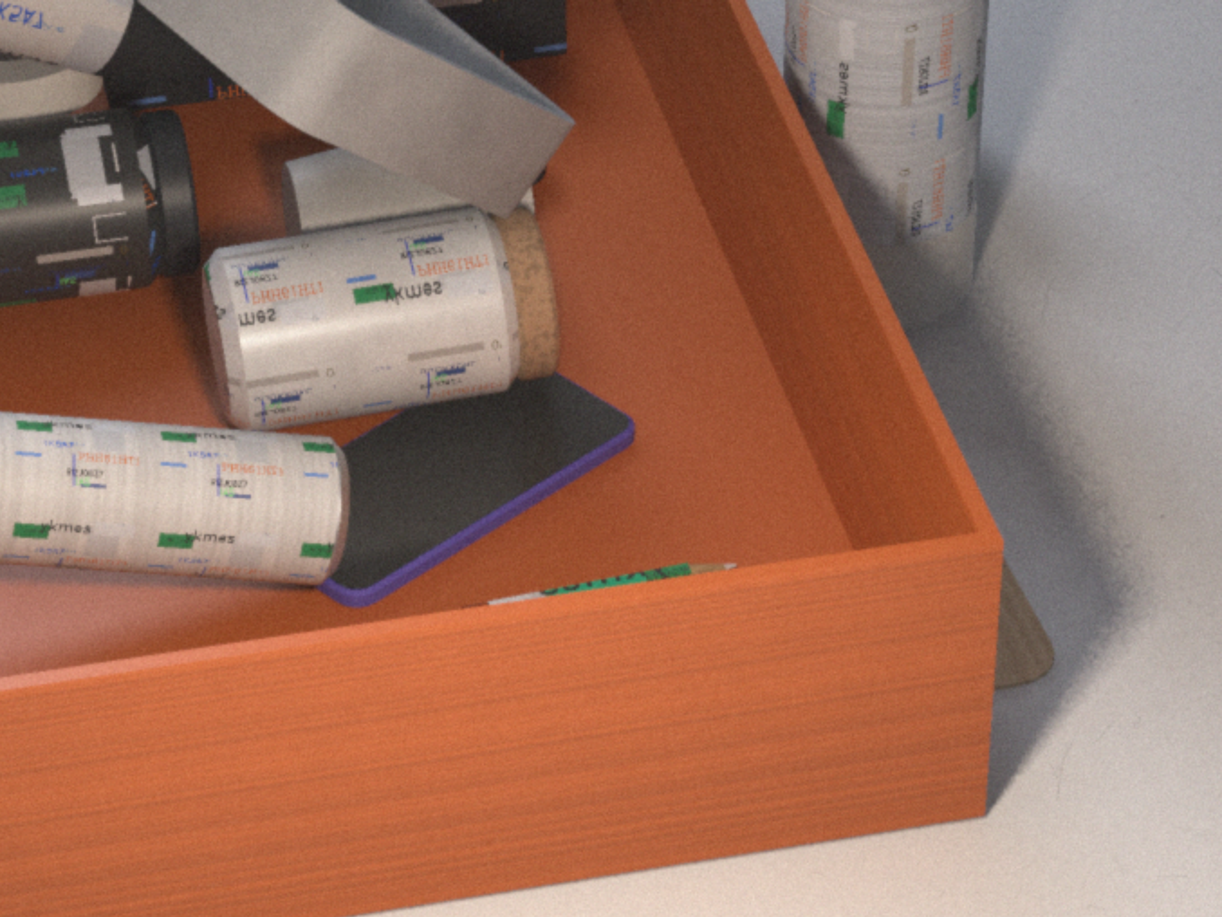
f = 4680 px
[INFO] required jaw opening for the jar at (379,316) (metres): 0.07
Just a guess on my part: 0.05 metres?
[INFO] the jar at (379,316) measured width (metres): 0.07
